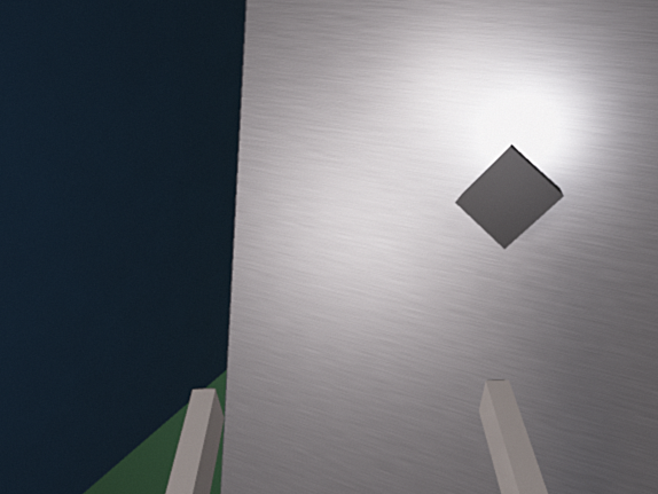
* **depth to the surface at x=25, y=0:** 20.9 in.
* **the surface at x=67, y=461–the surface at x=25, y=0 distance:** 23.6 in.
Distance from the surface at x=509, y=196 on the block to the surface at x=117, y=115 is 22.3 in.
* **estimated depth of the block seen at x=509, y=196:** 9.9 in.
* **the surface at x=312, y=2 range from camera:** 11.5 in.
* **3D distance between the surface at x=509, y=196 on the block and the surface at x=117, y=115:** 22.3 in.
